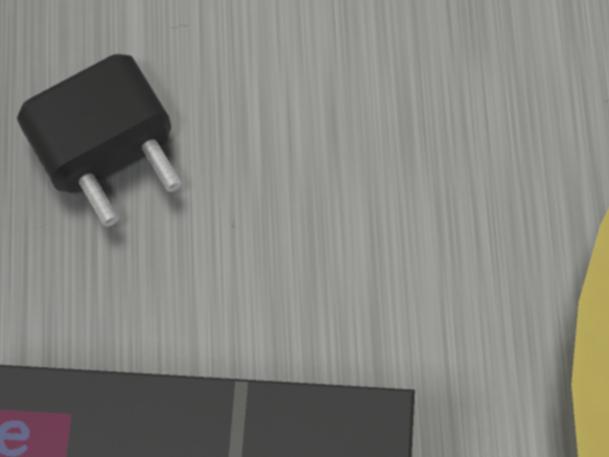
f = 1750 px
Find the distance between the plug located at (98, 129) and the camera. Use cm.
46.1
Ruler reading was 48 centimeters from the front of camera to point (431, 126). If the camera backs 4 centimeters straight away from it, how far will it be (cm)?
52
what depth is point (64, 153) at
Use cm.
46.1
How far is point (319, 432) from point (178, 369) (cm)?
8.7
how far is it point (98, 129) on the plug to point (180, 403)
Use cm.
10.7
